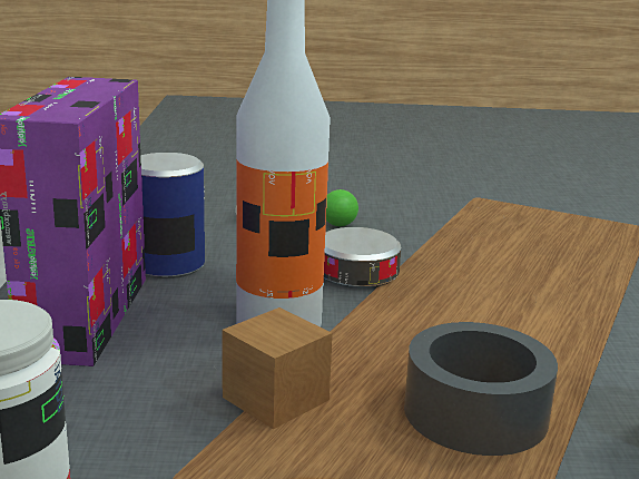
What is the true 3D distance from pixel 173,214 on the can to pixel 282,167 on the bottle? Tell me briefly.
Somewhere around 182mm.

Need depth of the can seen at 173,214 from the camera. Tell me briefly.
It's roughly 807mm from the lens.

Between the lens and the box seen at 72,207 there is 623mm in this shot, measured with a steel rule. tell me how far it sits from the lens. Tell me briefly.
That's 623mm.

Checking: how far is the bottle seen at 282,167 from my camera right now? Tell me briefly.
The camera is 666mm from the bottle seen at 282,167.

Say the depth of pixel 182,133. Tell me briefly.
That's 1372mm.

